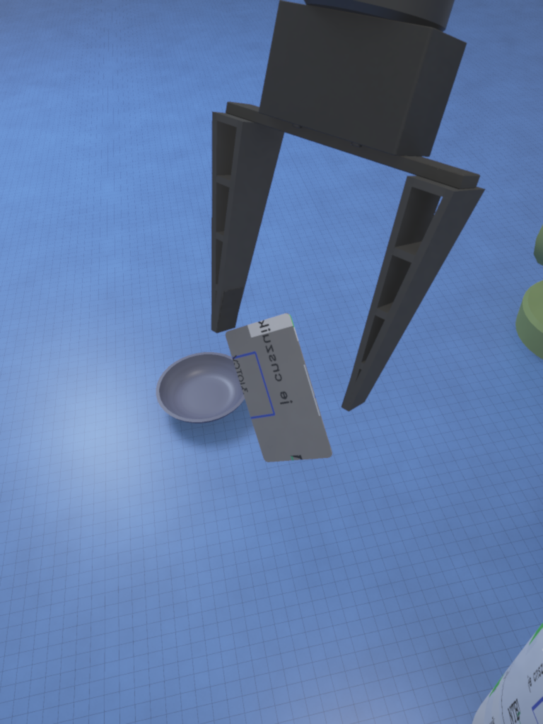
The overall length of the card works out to 9 centimetres.
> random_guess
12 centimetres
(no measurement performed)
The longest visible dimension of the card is 9 centimetres.
